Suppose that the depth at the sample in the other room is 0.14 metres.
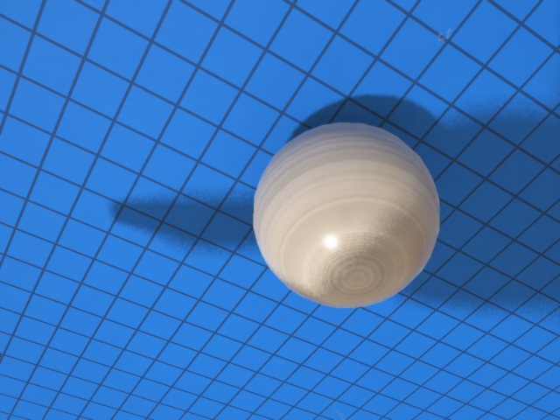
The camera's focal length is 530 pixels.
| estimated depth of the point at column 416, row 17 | 0.11 metres |
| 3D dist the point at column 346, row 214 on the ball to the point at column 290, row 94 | 0.04 metres |
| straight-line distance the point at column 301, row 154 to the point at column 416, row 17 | 0.04 metres |
